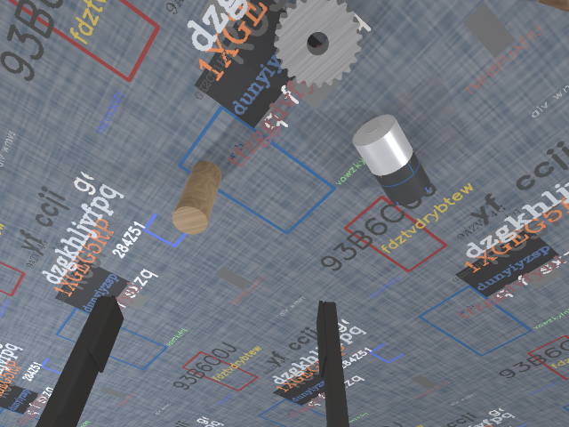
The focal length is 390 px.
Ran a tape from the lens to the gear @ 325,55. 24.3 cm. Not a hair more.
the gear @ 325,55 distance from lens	24.3 cm.
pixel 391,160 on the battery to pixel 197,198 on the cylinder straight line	13.8 cm.
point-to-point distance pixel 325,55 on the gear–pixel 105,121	17.2 cm.
